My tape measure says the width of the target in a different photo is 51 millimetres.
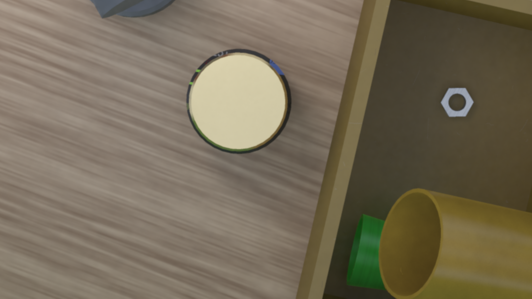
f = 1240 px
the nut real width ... 31 millimetres
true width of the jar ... 88 millimetres
